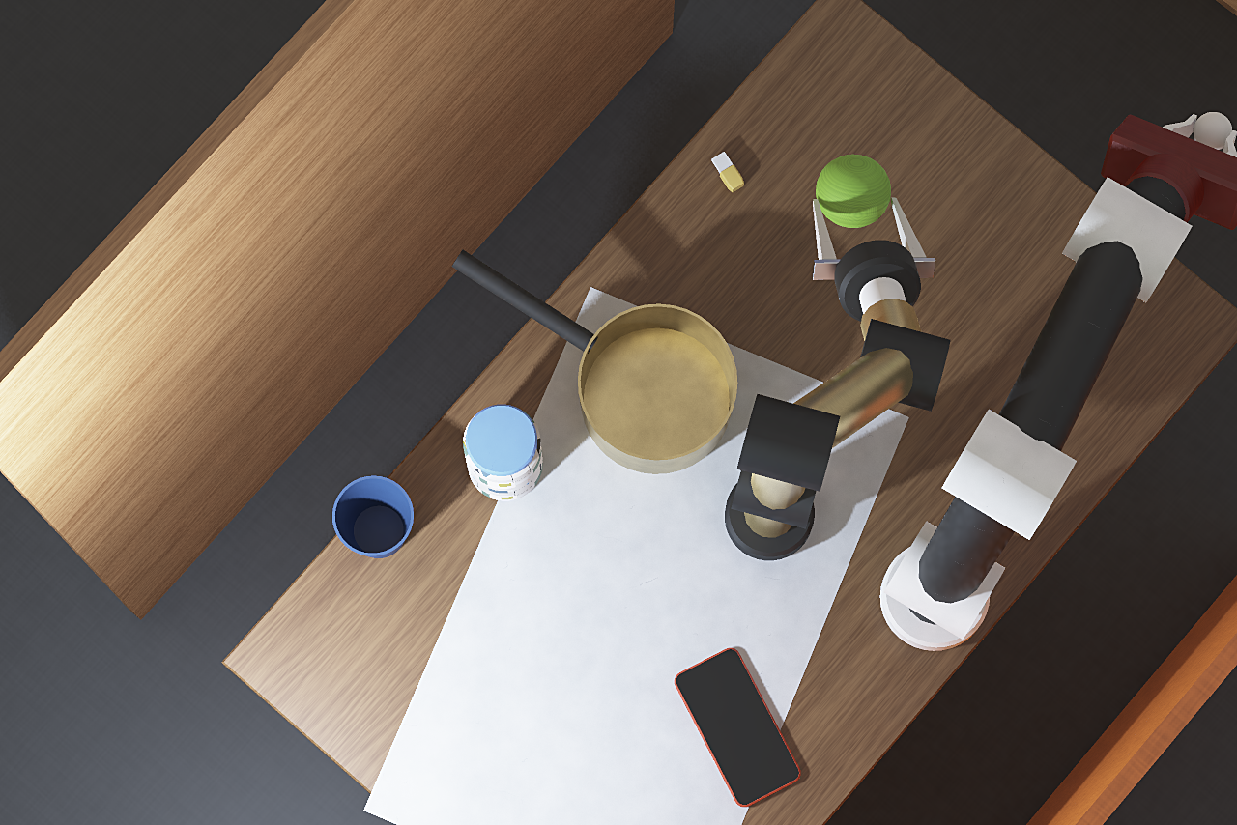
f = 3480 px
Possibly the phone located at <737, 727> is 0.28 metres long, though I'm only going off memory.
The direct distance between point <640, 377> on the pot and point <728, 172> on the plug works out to 0.25 metres.
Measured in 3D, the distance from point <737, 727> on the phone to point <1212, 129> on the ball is 0.8 metres.
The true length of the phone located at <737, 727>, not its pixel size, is 0.16 metres.
